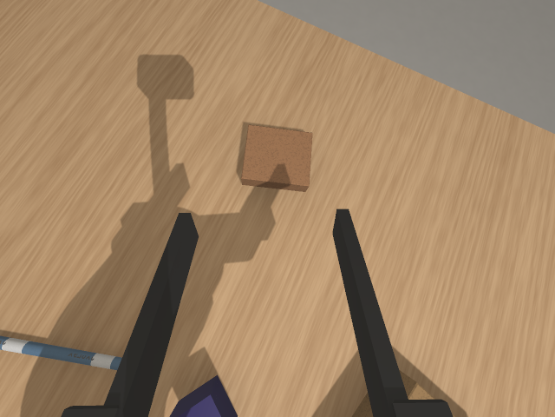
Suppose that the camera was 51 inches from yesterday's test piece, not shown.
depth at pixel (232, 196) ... 10 inches
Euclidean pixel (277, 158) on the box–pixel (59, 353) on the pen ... 9 inches
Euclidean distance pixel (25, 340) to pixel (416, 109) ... 17 inches
